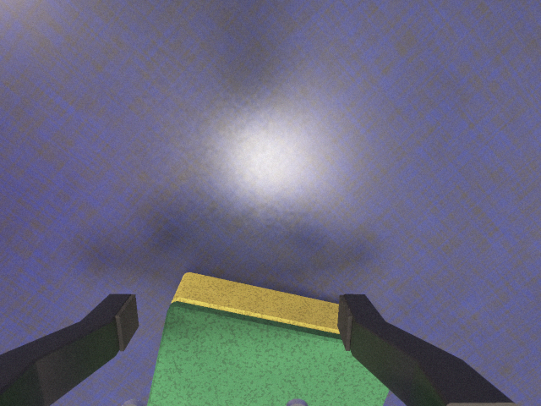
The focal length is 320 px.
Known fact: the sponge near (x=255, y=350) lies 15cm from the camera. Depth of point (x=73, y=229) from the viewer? approximately 16.9cm
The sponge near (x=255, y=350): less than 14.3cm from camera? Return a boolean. false
